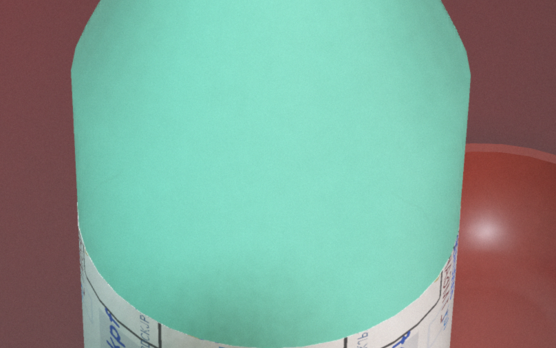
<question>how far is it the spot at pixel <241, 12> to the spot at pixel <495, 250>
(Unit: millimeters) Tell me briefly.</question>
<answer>approx 267 mm</answer>
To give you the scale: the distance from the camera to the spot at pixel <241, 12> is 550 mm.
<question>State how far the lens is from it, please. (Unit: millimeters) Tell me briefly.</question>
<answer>550 mm from the camera.</answer>
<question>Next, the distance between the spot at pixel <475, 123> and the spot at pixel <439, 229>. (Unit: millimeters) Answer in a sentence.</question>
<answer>It comes to 263 mm.</answer>
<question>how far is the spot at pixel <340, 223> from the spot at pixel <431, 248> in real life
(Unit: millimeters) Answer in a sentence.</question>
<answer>I get 32 mm.</answer>
